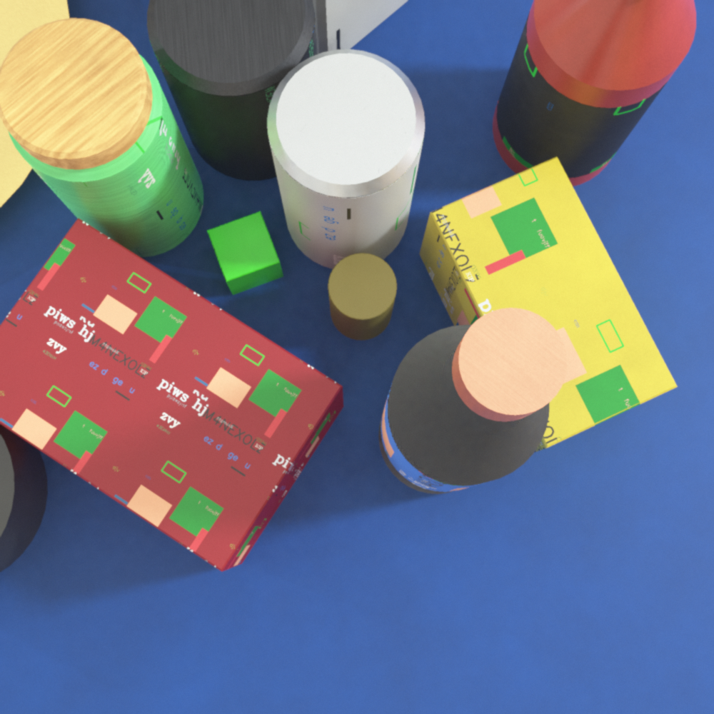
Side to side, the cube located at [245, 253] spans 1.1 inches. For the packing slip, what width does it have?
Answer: 1.1 inches.
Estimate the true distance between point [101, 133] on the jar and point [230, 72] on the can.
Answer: 2.6 inches.
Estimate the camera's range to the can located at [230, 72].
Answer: 15.3 inches.
